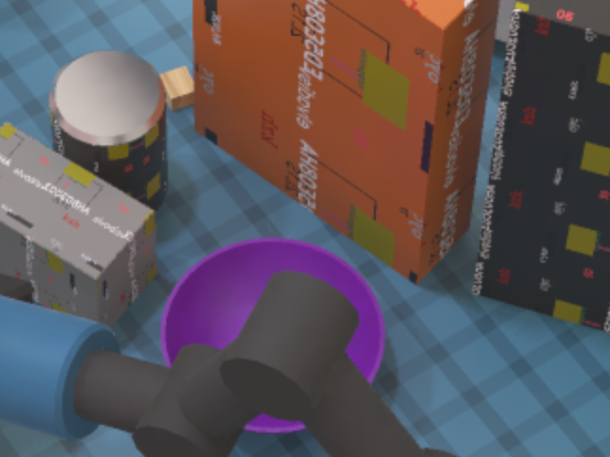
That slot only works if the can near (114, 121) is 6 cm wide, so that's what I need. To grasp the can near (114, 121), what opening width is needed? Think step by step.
Distance from the camera ≈ 190.7 cm
Endpoints: (51, 131), (165, 131)
Size in the image = 165 - 51 = 114 px
Focal length ≈ 3010 px
Real size = distance from the camera · size in the image / focal length = 190.7 · 114 / 3010 = 7.2 cm
